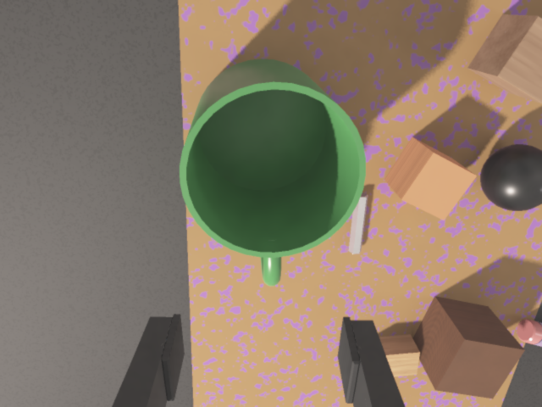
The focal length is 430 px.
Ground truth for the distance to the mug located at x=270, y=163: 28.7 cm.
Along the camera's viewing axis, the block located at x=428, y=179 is 26.8 cm out.
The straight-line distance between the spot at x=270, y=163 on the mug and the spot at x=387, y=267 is 12.8 cm.
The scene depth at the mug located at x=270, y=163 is 28.7 cm.
